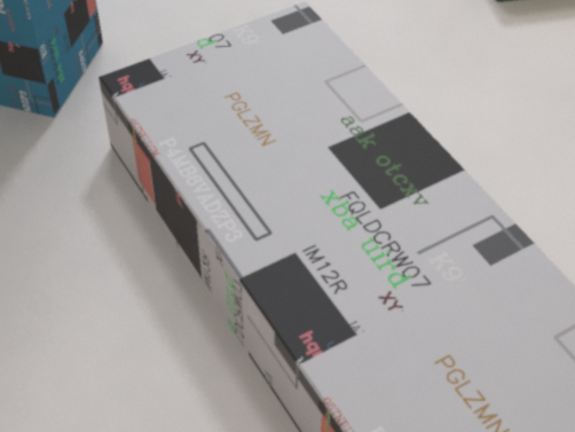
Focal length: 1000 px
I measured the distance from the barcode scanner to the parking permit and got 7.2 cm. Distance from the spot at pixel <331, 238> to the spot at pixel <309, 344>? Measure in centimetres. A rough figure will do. Around 4 cm.
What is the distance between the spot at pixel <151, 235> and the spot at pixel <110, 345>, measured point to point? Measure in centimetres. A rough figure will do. Estimated: 5 cm.
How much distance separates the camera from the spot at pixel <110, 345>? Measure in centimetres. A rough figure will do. Around 38 cm.
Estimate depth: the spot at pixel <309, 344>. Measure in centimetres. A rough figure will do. That's 33 cm.
